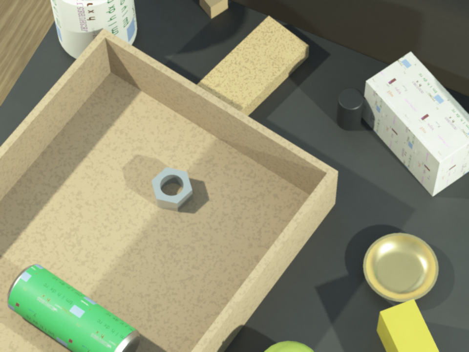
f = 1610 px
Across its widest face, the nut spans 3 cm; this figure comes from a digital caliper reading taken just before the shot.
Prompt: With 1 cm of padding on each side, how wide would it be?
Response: 5 cm

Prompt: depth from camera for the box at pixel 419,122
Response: About 127 cm

